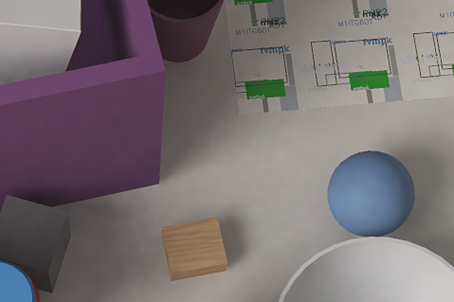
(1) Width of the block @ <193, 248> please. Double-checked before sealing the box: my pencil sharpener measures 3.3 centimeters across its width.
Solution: Approximately 4.5 centimeters.
